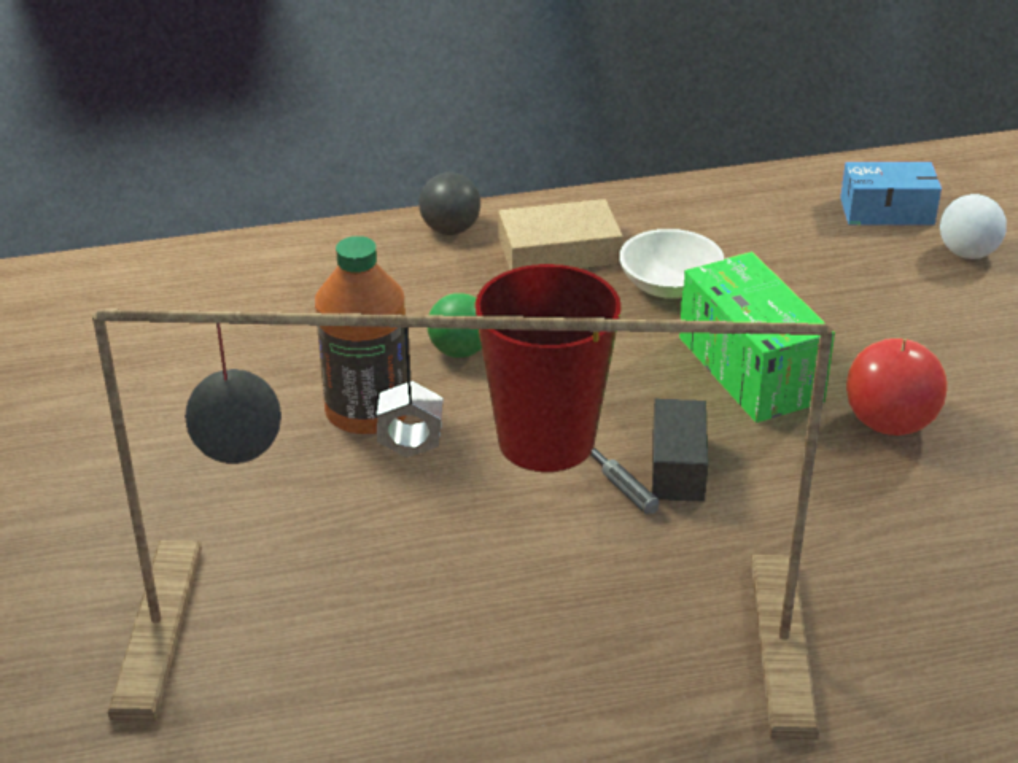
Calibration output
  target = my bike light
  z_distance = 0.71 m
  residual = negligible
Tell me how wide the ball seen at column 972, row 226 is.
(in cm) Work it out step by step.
Distance ≈ 145.8 cm
Edges: (940, 227), (1006, 227)
Size in the image = 1006 - 940 = 66 px
Focal length ≈ 1660 px
Physical size = distance · size in the image / focal length = 145.8 · 66 / 1660 = 5.8 cm
